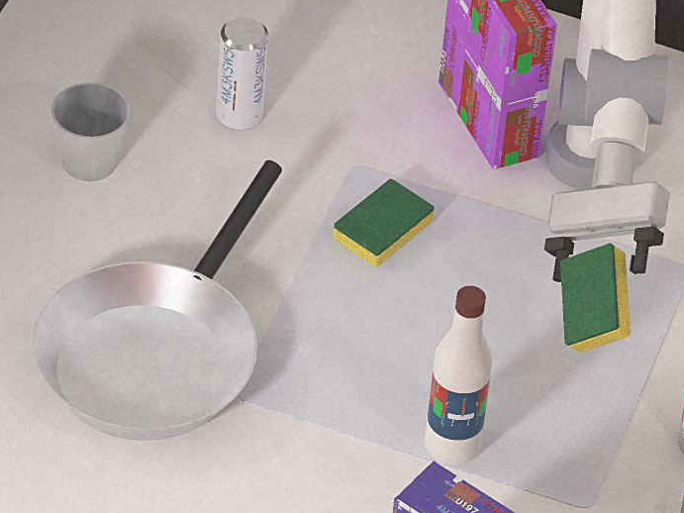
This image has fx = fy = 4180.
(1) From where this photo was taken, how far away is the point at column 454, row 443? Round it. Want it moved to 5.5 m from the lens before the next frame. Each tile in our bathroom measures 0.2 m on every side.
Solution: about 4.4 m
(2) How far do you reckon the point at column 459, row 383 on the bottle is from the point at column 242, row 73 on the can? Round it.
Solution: about 0.5 m
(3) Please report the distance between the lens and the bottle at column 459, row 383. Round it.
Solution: about 4.3 m
